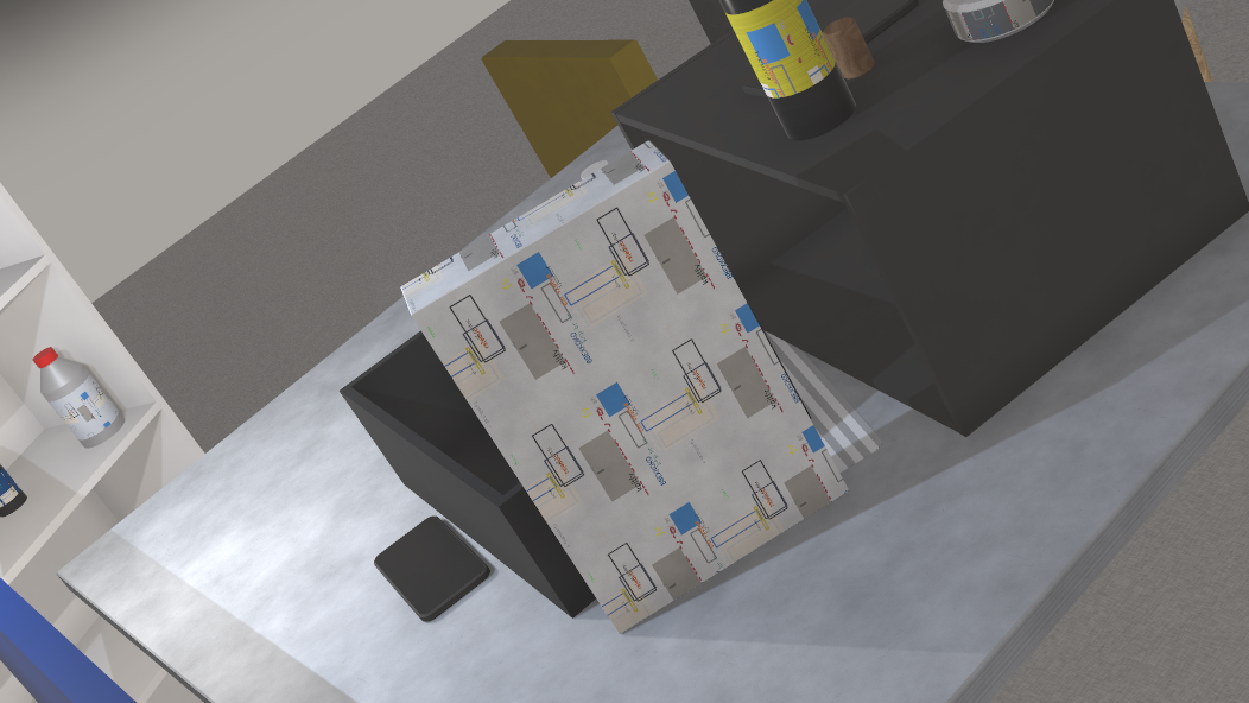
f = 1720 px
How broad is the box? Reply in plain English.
Roughly 0.21 meters.

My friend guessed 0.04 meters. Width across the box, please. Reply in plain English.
Roughly 0.21 meters.

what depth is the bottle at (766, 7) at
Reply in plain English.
The bottle at (766, 7) sits about 1.29 meters away.

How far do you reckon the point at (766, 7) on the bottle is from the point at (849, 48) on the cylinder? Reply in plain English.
0.12 meters

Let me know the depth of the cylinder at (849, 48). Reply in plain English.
I'd estimate 1.39 meters.

